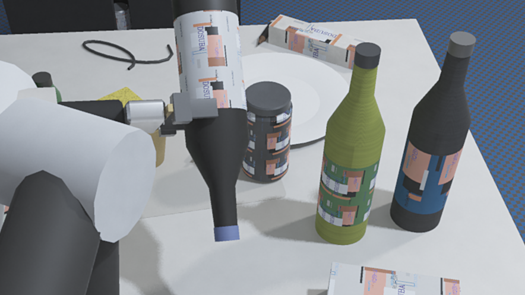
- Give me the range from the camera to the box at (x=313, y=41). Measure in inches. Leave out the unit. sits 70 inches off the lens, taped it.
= 70
